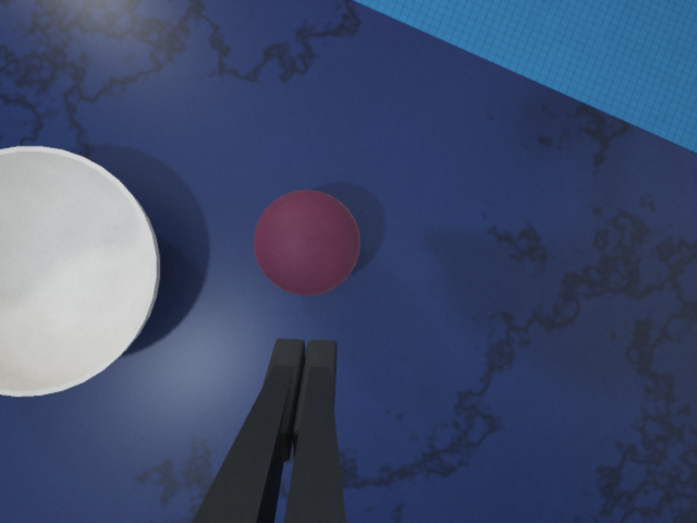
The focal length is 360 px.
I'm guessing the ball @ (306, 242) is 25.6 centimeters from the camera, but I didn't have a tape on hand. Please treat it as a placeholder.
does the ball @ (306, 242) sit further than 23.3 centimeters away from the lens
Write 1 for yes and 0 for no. 0
